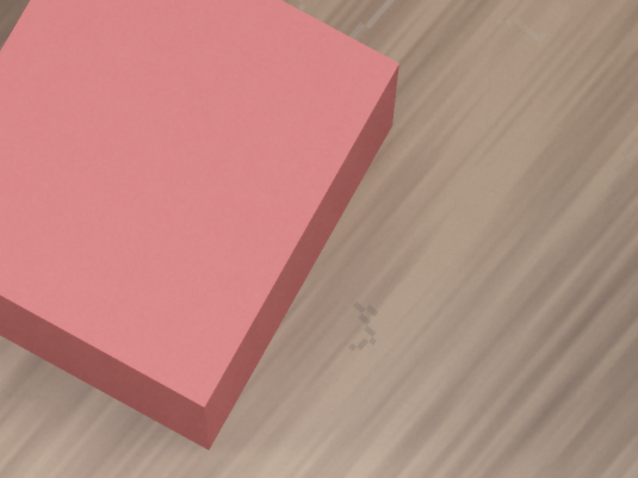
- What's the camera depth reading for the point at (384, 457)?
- approximately 52.6 centimeters
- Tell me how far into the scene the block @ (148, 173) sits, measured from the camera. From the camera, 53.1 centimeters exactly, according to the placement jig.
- 53.1 centimeters
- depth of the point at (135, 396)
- approximately 54.7 centimeters
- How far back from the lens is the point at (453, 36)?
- approximately 56.9 centimeters
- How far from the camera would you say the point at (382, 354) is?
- approximately 56.1 centimeters
